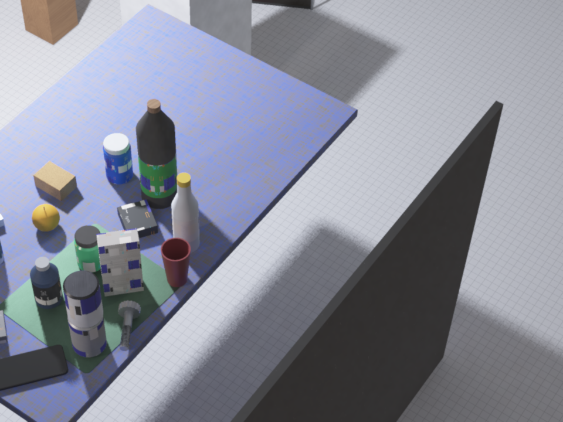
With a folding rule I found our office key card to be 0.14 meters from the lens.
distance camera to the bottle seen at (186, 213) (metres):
2.79
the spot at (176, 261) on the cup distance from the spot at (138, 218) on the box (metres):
0.23
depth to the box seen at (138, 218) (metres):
2.92
